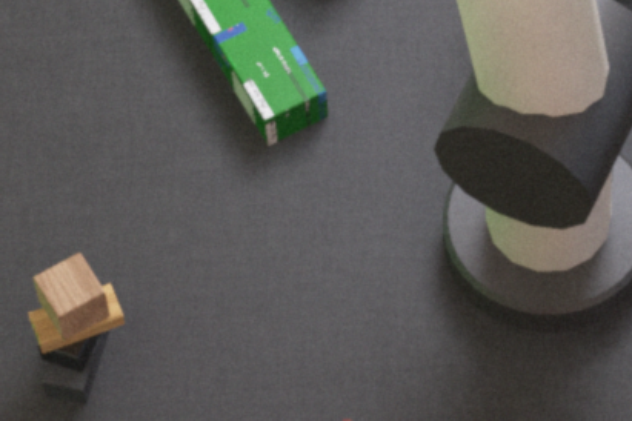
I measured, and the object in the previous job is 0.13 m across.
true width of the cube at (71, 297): 0.04 m.
